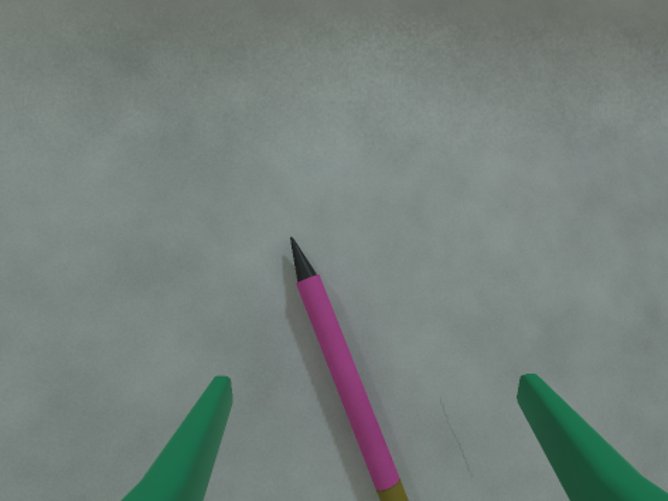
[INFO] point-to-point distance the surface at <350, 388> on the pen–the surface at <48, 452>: 4.3 in.
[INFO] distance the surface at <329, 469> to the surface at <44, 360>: 4.5 in.
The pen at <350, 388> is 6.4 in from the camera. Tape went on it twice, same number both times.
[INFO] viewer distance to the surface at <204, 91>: 7.2 in.
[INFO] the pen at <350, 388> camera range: 6.4 in.
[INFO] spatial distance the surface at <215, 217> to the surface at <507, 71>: 6.7 in.
